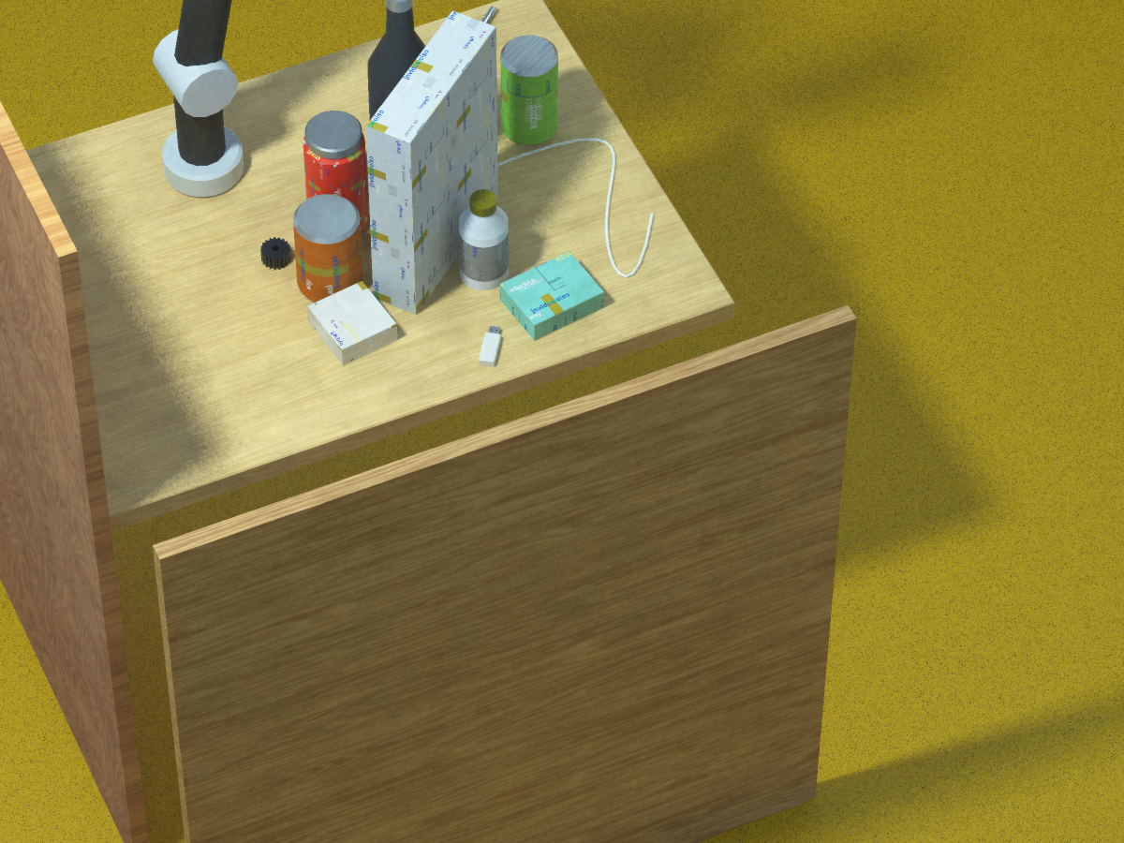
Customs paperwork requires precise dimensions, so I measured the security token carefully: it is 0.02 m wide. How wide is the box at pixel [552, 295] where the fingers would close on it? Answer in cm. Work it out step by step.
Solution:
Depth: about 490.2 cm
Edge pixels: (512, 314), (590, 277)
Size in pixels = sqrt((590 - 512)^2 + (314 - 277)^2) = 86 px
Focal length: about 4390 px
Real size = depth * size in pixels / focal length = 490.2 * 86 / 4390 = 9.6 cm
